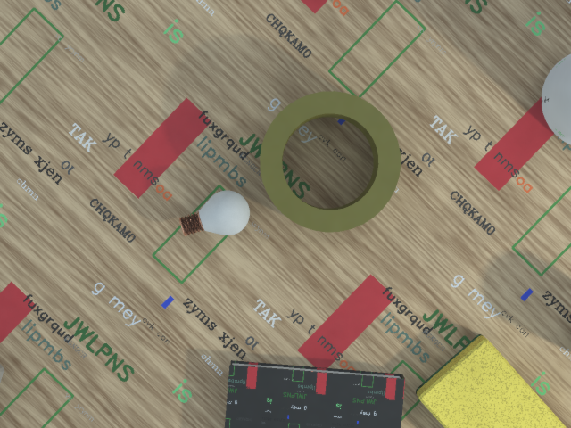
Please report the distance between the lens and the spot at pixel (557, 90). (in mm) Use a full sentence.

The spot at pixel (557, 90) is at a depth of 833mm.

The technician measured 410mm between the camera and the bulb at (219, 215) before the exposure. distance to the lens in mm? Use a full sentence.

The bulb at (219, 215) sits 410mm from the camera.

